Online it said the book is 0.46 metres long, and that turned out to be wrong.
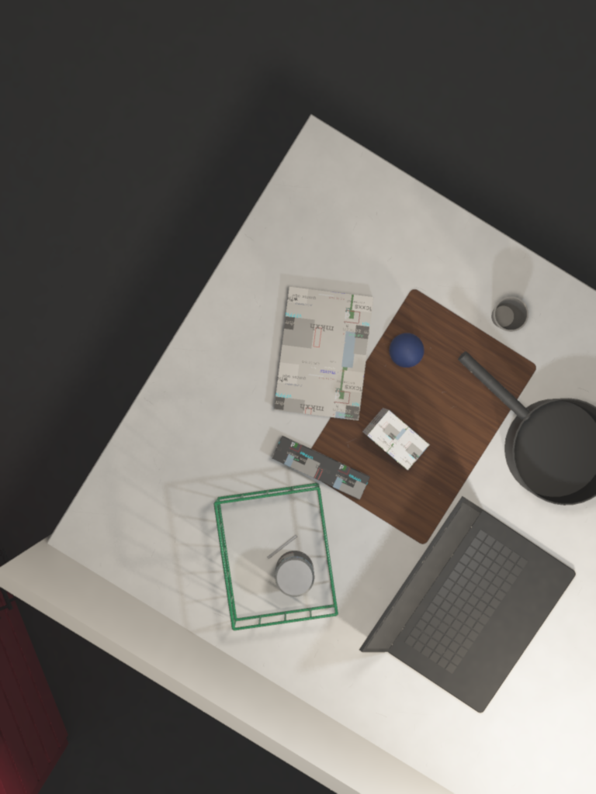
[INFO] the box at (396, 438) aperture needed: 0.06 metres
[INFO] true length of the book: 0.24 metres
